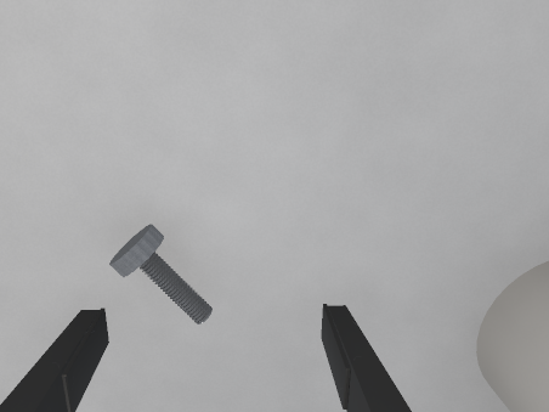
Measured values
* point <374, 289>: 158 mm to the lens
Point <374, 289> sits 158 mm from the camera.
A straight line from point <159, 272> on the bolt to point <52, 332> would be 58 mm long.
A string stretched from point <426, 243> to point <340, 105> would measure 63 mm.
